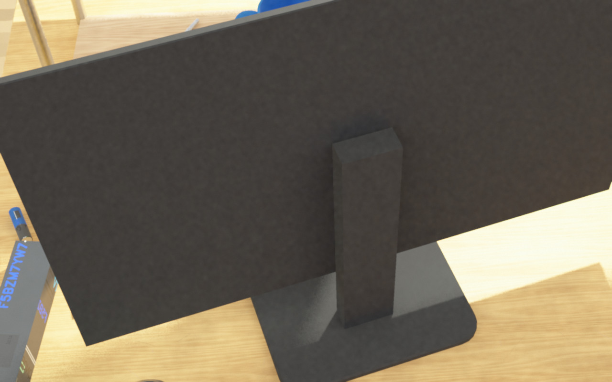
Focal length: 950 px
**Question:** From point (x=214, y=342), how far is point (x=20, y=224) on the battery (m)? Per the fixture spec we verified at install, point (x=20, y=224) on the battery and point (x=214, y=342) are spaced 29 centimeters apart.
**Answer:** 0.29 meters

